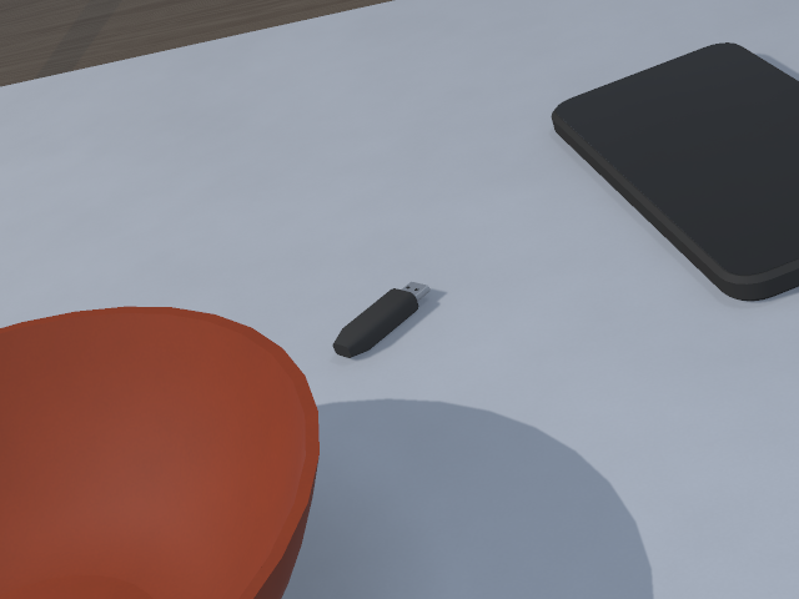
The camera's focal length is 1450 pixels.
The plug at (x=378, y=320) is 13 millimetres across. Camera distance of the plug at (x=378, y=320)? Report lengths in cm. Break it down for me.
True size: about 1.3 cm, as given
Endpoints: (370, 305), (392, 331)
Size in the image = sqrt((392 - 370)^2 + (331 - 305)^2) = 34 px
Distance from the camera = focal length * true size / size in the image = 1450 * 1.3 / 34 = 55.4 cm
